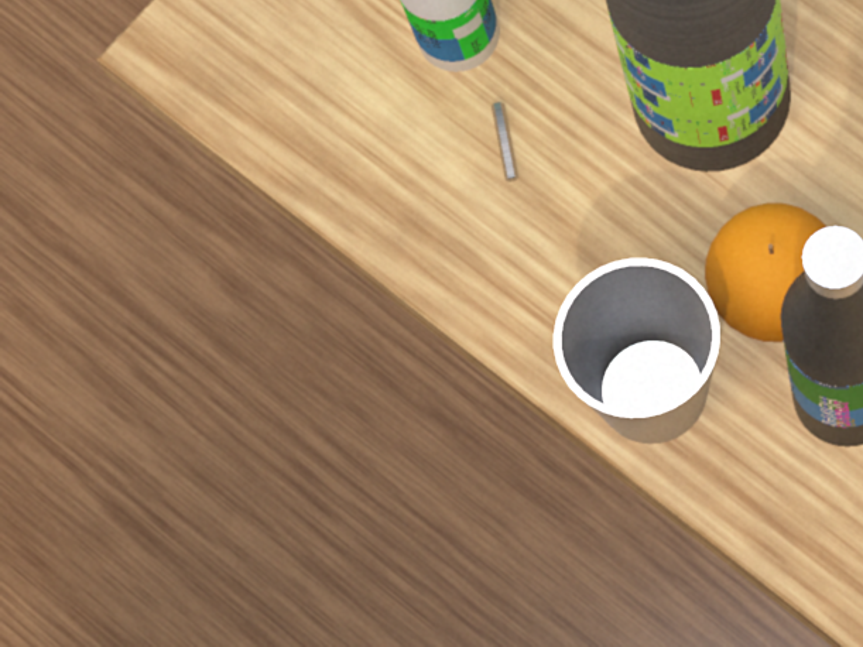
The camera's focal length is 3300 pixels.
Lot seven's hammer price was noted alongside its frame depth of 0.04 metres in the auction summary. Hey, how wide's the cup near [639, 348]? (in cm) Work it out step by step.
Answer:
Depth: about 169.1 cm
Endpoints: (580, 282), (704, 406)
Size in pixels = sqrt((704 - 580)^2 + (406 - 282)^2) = 175 px
True size = depth * size in pixels / focal length = 169.1 * 175 / 3300 = 9.0 cm
